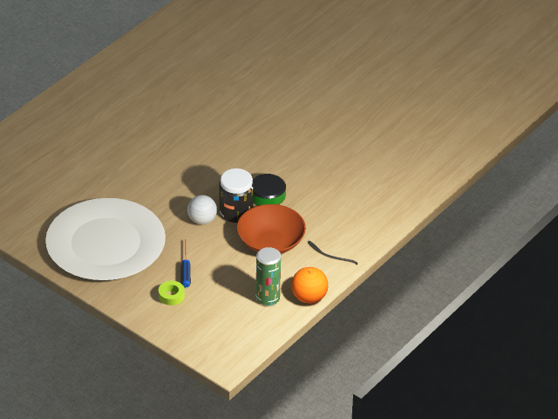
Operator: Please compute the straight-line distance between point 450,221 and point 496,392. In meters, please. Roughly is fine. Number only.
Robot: 1.4
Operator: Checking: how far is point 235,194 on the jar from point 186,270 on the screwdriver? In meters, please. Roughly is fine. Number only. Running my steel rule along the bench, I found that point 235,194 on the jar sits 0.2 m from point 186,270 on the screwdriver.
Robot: 0.2
